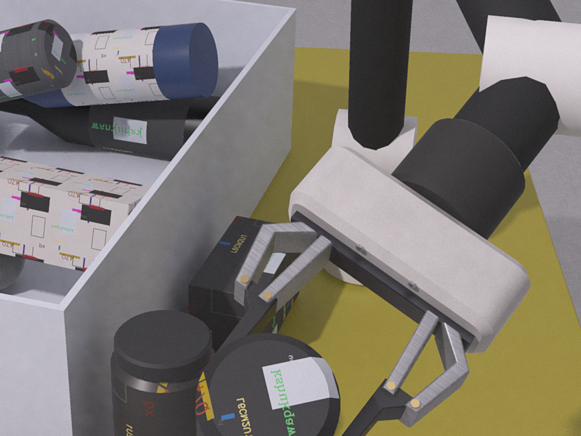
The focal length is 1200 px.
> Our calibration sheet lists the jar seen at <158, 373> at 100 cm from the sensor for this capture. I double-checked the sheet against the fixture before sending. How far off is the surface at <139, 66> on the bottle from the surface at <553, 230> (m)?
Approximately 1.881m
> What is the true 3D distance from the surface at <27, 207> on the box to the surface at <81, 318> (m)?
Approximately 0.246m
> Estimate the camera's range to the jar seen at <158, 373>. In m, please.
1m
